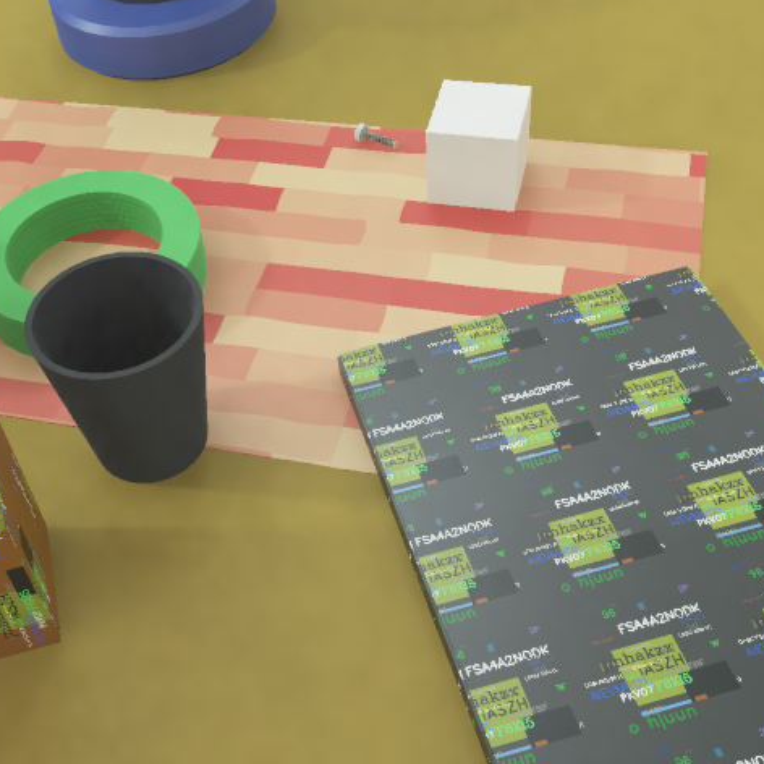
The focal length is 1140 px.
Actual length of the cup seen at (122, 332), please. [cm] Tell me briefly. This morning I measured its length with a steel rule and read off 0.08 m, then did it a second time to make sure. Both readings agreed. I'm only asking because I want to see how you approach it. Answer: 8 centimeters end to end.
